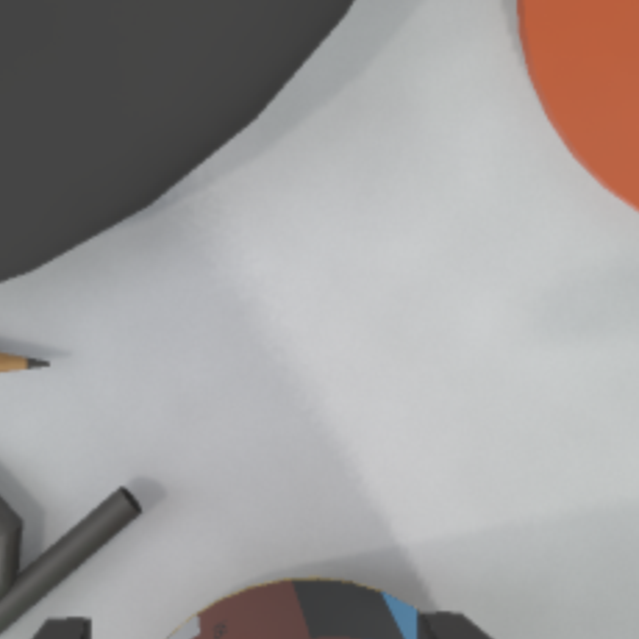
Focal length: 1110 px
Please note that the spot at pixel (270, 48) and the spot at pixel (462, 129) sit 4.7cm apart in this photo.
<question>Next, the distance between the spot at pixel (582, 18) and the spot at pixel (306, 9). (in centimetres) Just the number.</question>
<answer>5.7</answer>
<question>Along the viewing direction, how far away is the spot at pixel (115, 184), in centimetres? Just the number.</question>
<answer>18.7</answer>
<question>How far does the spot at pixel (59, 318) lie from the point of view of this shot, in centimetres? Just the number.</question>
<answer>21.1</answer>
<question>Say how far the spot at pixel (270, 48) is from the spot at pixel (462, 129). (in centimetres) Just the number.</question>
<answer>4.7</answer>
